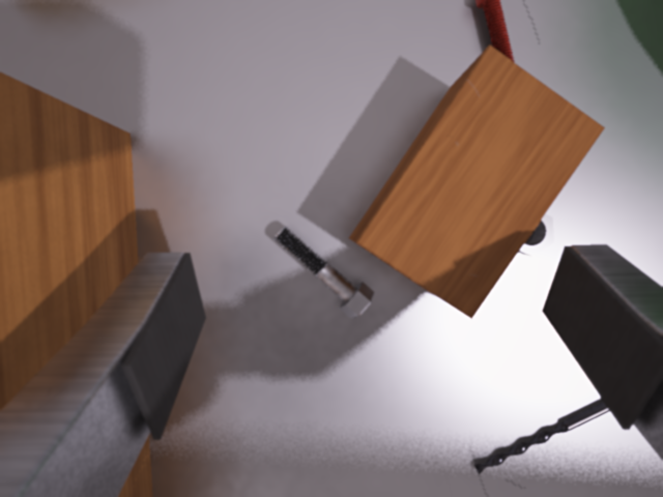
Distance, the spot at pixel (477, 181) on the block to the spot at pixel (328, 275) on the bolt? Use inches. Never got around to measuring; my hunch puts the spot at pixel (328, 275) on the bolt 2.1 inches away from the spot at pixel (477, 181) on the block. 1.9 inches
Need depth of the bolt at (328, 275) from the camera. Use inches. 4.6 inches
